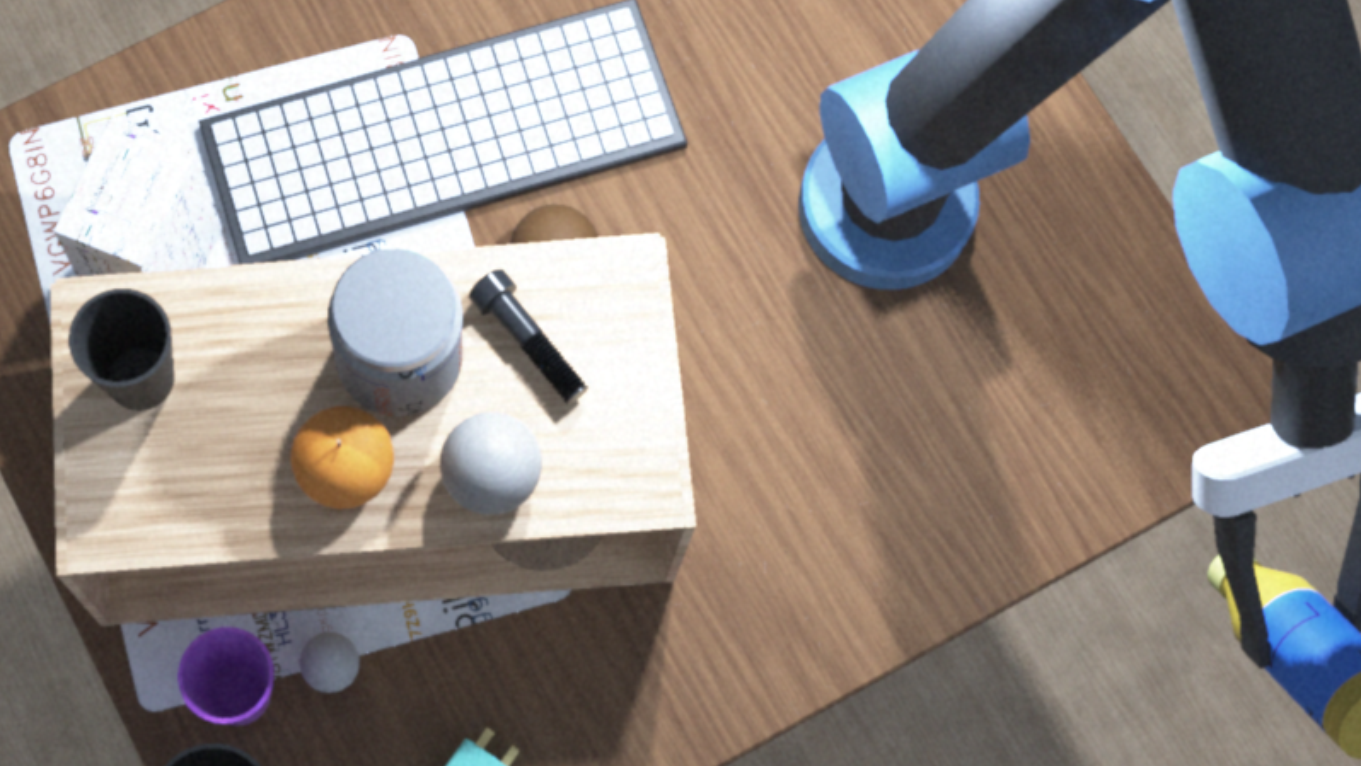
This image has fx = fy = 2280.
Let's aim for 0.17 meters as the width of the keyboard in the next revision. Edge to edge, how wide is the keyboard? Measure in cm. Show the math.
Depth ≈ 176.0 cm
Opposite edges: (421, 57), (465, 210)
Size in pixels = √((465 − 421)² + (210 − 57)²) = 159 px
Real size = depth × size in pixels / focal length = 176.0 × 159 / 2280 = 12.3 cm
